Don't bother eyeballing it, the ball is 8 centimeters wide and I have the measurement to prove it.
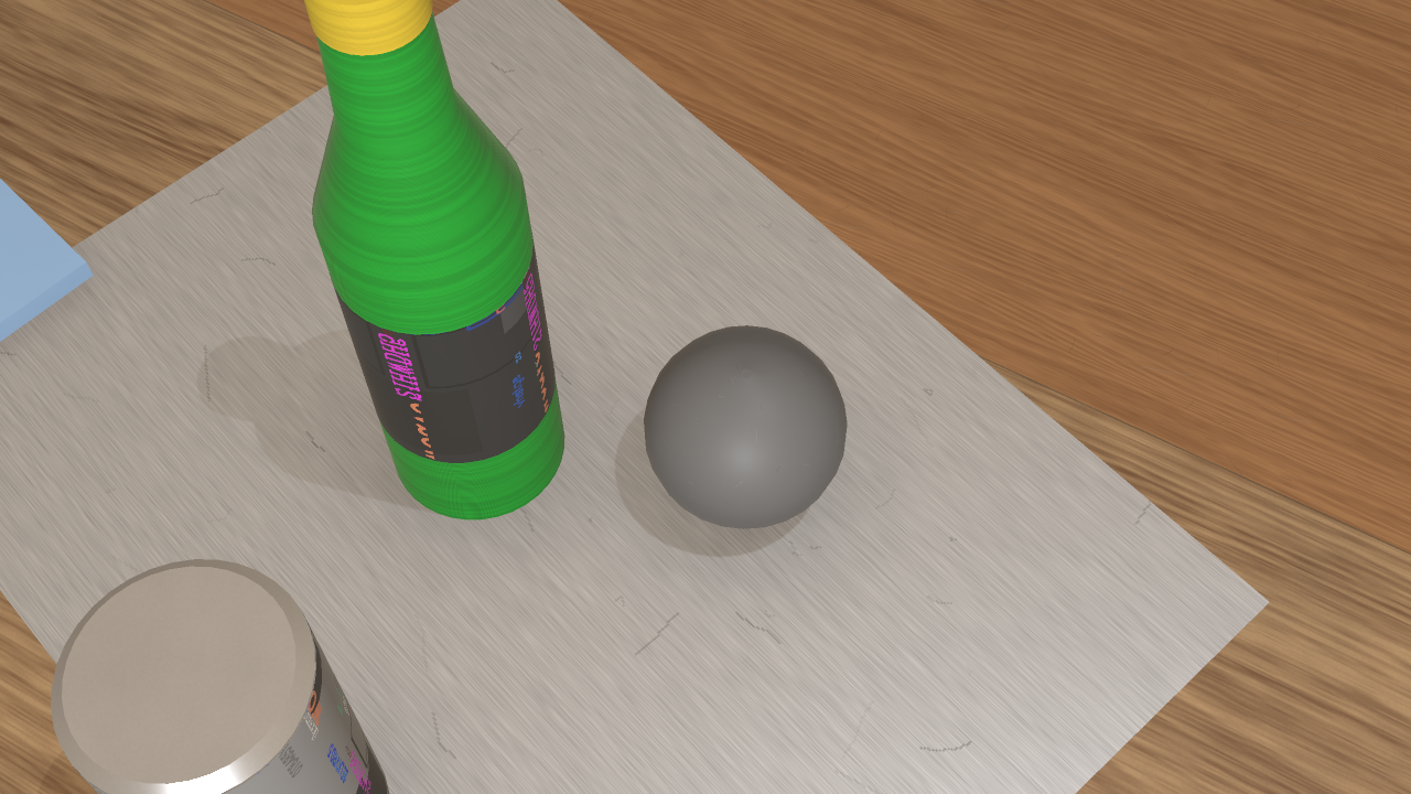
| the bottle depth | 59 centimeters. |
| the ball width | 8 centimeters. |
